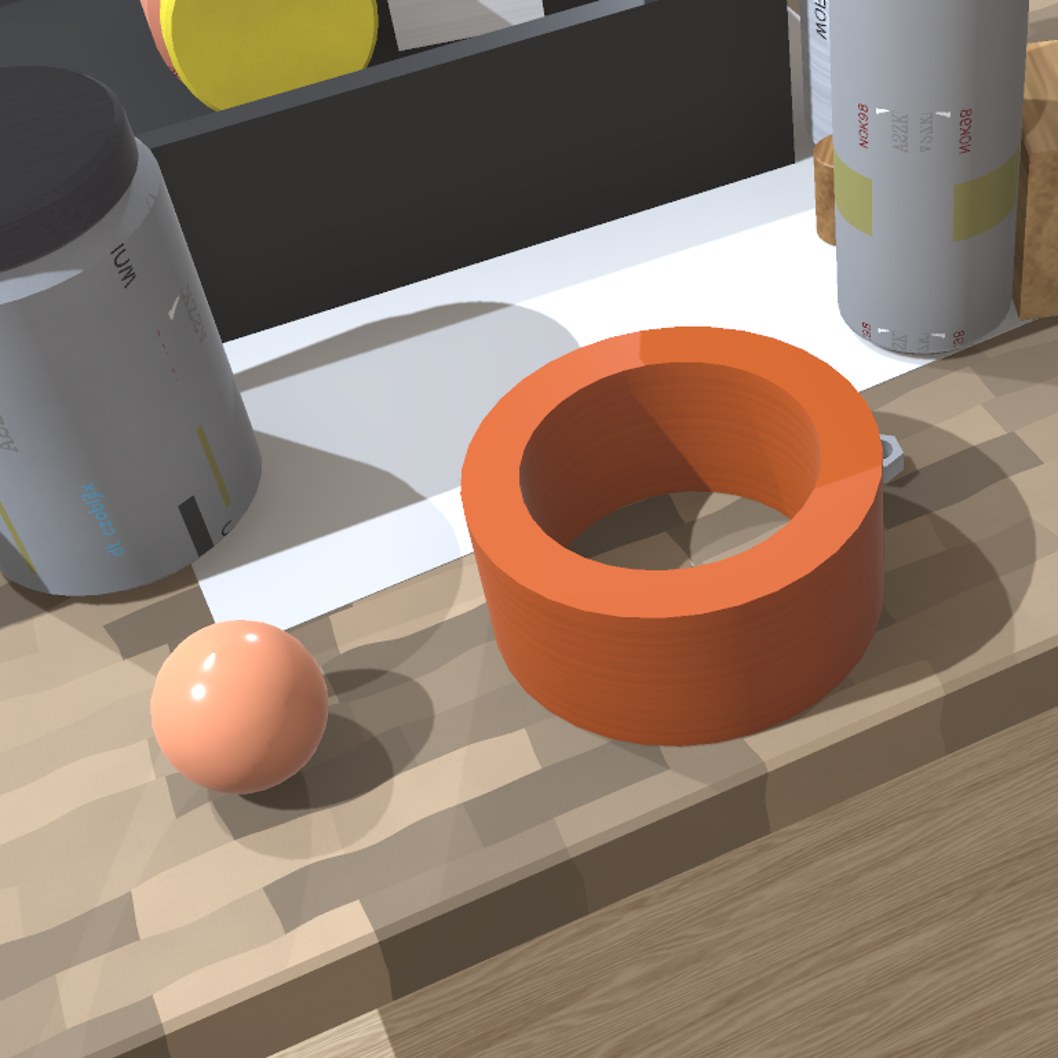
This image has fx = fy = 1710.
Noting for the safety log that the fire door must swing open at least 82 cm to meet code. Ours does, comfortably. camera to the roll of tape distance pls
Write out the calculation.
True span: about 10.0 cm
Endpoints: (482, 580), (882, 491)
Apparent span = sqrt((882 - 482)^2 + (580 - 491)^2) = 410 px
Depth = focal length * true span / apparent span = 1710 * 10.0 / 410 = 41.7 cm
